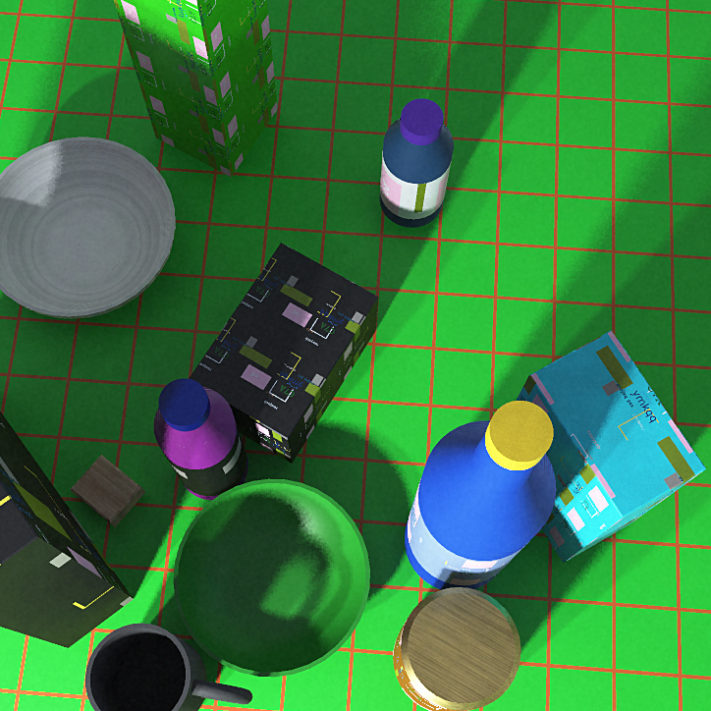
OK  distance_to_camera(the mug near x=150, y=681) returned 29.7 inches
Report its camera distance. 29.7 inches
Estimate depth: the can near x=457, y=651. roughly 26 inches
